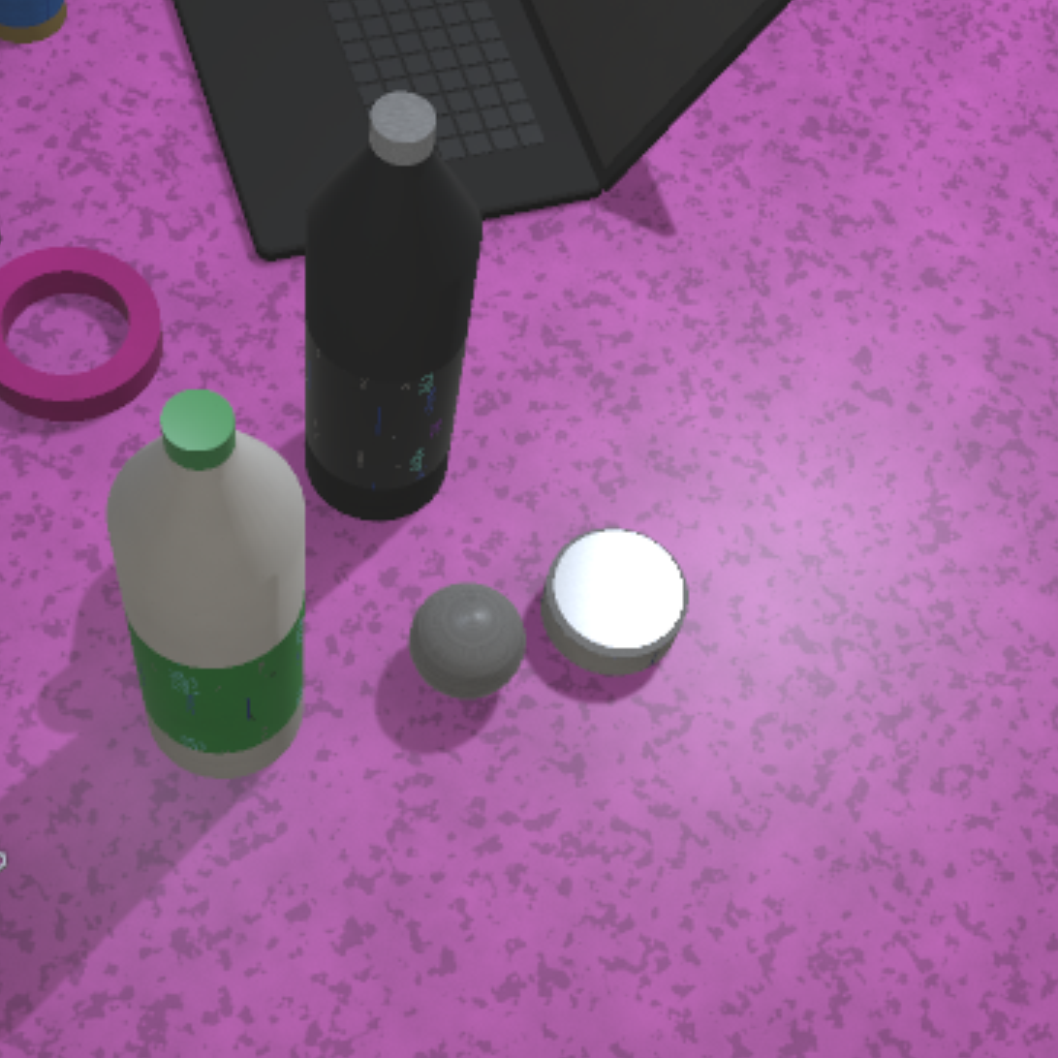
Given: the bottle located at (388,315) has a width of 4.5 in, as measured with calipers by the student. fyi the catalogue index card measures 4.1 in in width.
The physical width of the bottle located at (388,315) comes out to 4.5 in.
